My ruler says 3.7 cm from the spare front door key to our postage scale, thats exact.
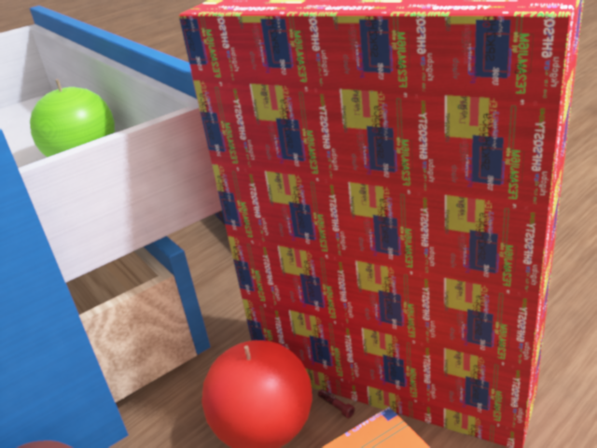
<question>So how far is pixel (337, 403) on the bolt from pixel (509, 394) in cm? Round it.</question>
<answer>12 cm</answer>
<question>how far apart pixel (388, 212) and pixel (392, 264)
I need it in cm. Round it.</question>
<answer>4 cm</answer>
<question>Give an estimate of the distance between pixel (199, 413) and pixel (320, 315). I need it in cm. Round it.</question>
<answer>12 cm</answer>
